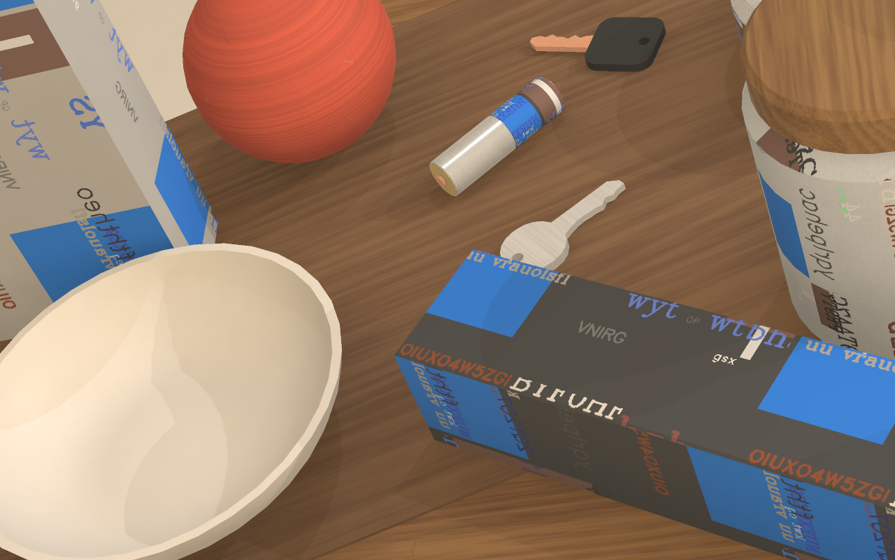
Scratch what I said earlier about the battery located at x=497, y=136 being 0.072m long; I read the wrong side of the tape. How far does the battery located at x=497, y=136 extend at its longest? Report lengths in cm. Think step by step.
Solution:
Depth: about 65.7 cm
Edge pixels: (438, 183), (556, 88)
Size in pixels = sqrt((556 - 438)^2 + (183 - 88)^2) = 151 px
Focal length: about 1960 px
Physical size = depth * size in pixels / focal length = 65.7 * 151 / 1960 = 5.1 cm
